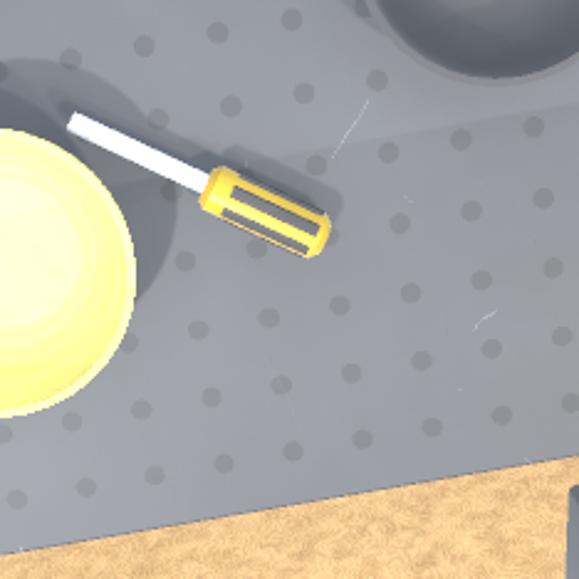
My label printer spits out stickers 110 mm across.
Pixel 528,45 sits 382 mm from the camera.
